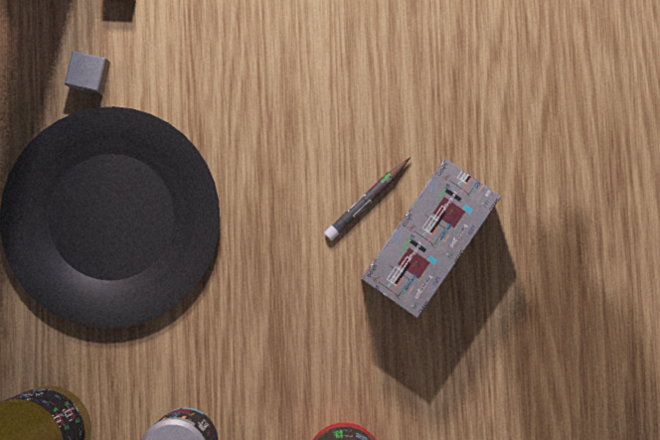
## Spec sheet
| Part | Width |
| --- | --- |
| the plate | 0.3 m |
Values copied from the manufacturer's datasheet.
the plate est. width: 0.3 m.
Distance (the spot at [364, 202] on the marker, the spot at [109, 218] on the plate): 0.35 m.
